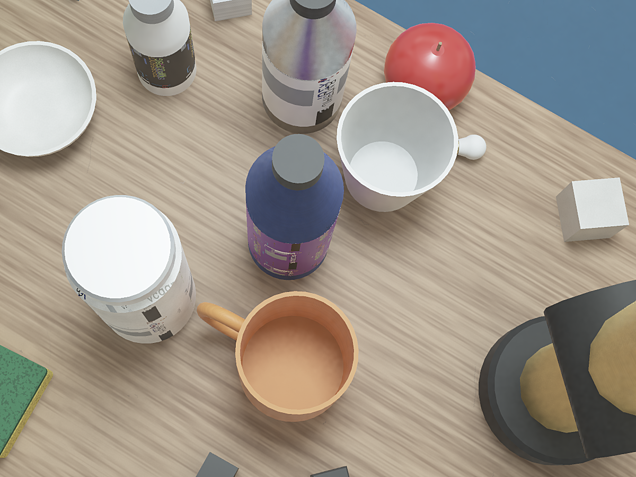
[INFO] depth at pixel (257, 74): 71.2 cm
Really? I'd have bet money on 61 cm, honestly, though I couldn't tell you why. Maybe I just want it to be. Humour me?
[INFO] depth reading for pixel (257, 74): 71.2 cm
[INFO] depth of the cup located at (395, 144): 69.9 cm
